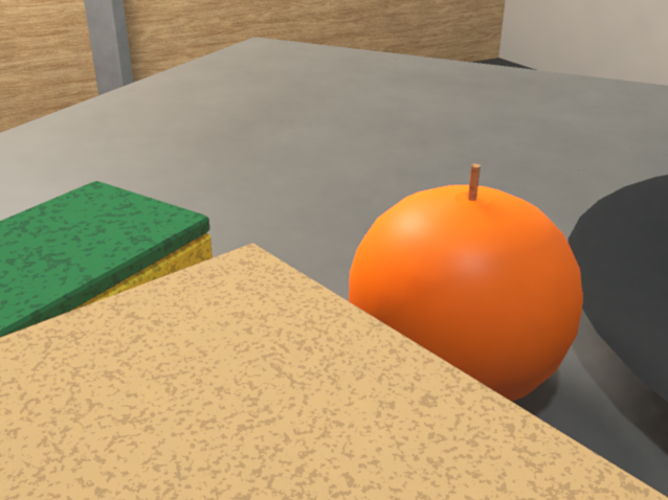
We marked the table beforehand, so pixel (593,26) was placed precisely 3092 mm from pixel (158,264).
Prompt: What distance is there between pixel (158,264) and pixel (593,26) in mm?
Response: 3092 mm

